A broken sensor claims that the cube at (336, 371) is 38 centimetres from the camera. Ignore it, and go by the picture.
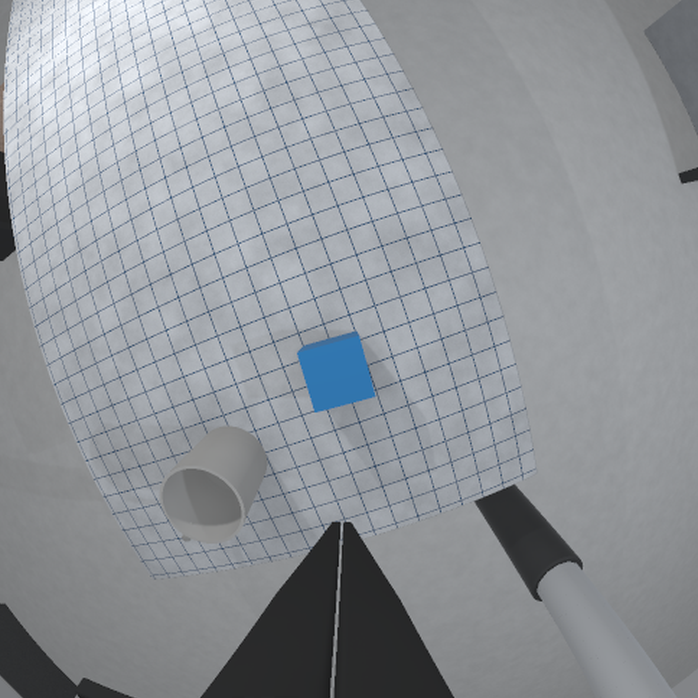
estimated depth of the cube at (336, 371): 33 centimetres
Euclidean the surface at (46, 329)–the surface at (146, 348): 17 centimetres
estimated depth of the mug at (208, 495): 37 centimetres
